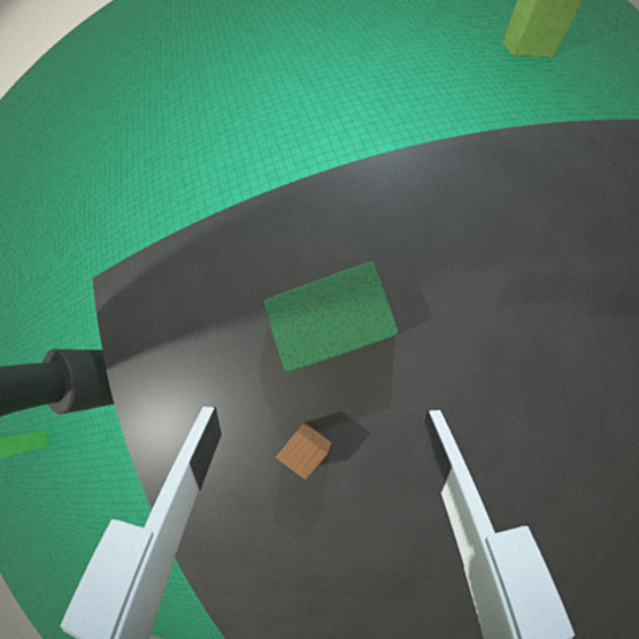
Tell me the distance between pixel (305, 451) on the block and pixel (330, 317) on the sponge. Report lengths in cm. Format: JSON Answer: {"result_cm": 11.6}
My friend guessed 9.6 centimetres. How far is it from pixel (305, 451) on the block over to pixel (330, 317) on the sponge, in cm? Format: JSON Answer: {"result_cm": 11.6}
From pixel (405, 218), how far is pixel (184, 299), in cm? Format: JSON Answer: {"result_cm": 24}
